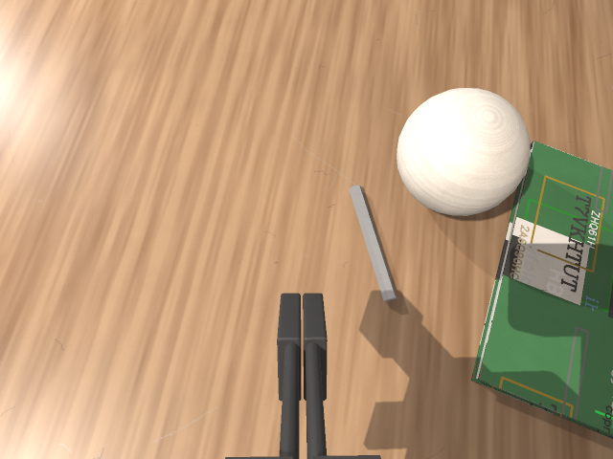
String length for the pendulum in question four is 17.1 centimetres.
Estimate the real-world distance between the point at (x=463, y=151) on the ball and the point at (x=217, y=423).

They're about 18.1 centimetres apart.

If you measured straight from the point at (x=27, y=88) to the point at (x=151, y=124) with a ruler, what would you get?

About 8.2 centimetres, straight-line.

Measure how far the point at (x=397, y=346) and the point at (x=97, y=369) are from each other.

I get 15.6 centimetres.

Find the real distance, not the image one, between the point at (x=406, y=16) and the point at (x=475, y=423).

About 27.7 centimetres apart.

